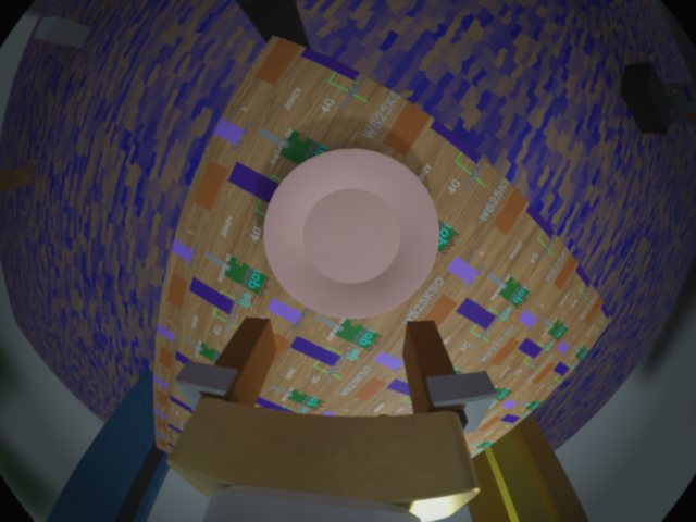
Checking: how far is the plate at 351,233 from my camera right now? About 28.1 centimetres.
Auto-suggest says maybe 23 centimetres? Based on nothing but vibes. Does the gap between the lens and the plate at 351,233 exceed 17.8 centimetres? Yes.
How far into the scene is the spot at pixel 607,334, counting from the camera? About 134.4 centimetres.
